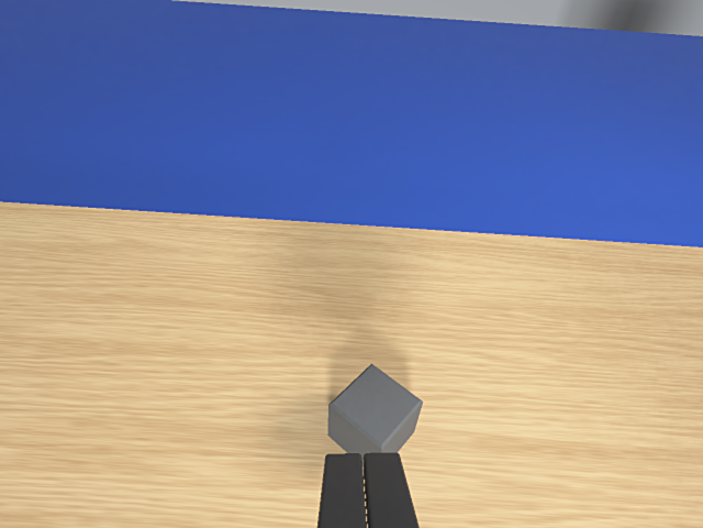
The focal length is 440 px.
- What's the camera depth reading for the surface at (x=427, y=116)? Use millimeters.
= 2349
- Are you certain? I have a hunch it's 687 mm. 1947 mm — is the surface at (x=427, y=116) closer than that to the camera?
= No
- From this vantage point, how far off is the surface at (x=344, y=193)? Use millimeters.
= 1729
